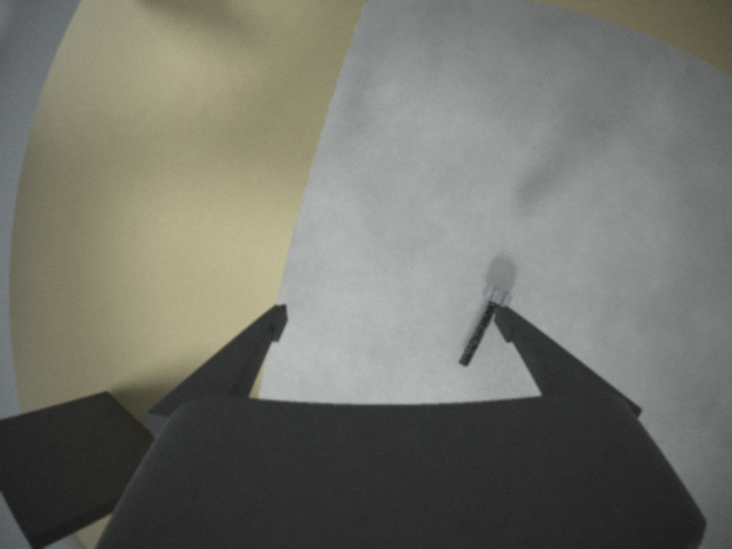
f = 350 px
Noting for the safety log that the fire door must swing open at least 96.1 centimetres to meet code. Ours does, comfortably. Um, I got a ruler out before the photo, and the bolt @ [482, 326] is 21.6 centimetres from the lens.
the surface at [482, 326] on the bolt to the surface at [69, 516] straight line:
160.9 centimetres
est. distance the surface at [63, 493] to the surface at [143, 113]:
185.8 centimetres
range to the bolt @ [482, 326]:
21.6 centimetres
